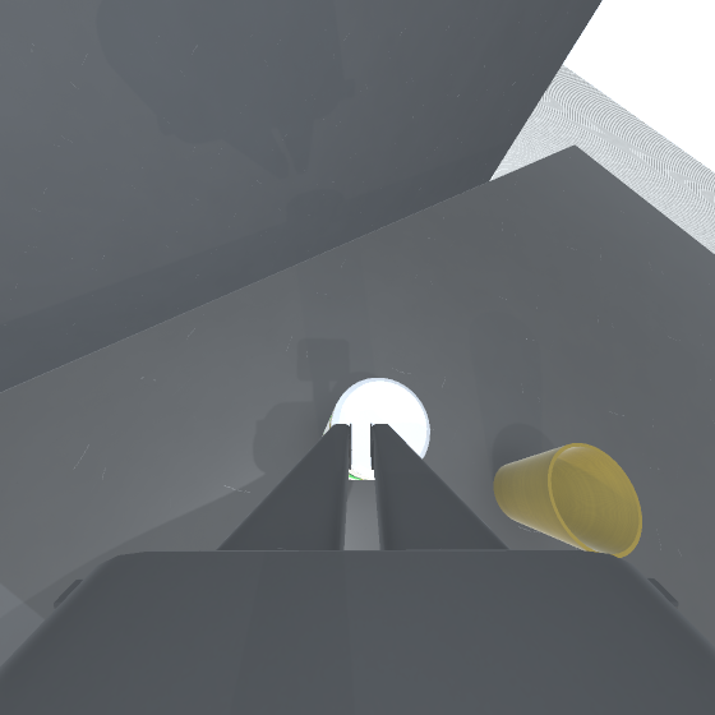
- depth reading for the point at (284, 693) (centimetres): 3.5
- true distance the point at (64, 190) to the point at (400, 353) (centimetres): 38.4
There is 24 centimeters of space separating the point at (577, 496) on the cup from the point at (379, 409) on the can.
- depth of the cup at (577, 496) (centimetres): 27.1
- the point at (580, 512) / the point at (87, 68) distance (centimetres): 58.1
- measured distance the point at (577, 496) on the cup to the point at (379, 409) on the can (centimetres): 24
